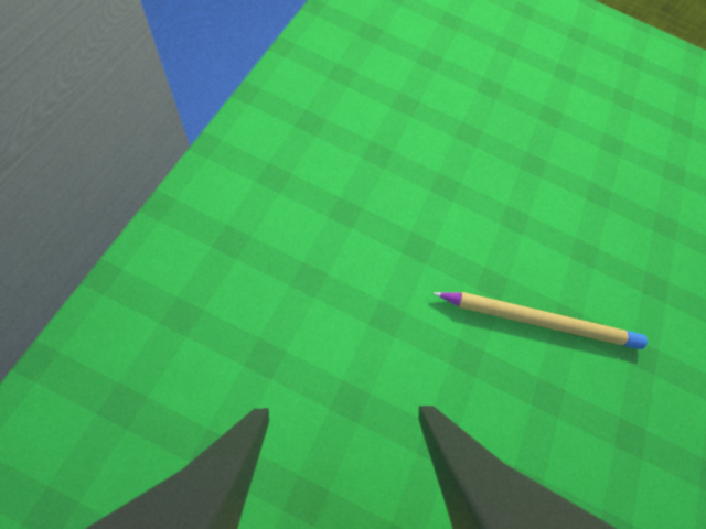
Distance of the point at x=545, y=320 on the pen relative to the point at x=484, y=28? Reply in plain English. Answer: I get 21.1cm.
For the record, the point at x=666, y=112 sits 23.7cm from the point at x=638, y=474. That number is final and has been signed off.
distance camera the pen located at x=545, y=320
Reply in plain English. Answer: That's 21.2cm.
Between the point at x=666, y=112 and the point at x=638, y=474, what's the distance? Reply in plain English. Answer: It comes to 23.7cm.
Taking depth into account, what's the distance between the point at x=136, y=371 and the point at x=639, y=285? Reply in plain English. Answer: Straight line: 26cm.
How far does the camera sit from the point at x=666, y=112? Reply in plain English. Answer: The depth is 29.1cm.
